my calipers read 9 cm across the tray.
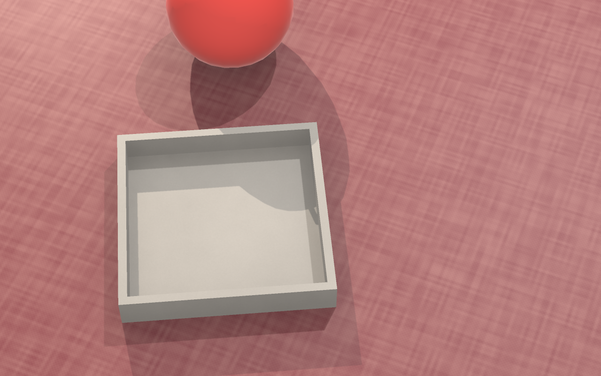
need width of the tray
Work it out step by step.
Physical span = 9.0 cm (as stated)
No estimate is needed, so the answer is 9.0 cm.
